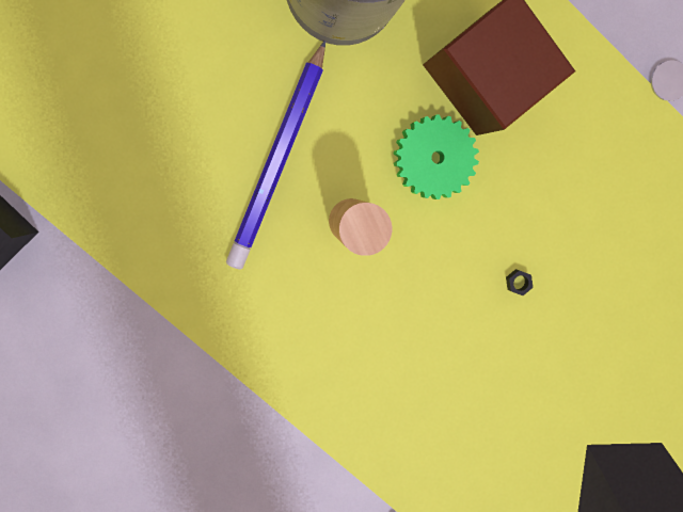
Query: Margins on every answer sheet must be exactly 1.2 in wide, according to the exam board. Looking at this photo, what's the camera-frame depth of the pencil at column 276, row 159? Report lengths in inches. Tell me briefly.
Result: Roughly 15.2 in from the viewpoint.
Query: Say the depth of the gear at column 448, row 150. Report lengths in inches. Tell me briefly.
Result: Somewhere near 15.4 in.
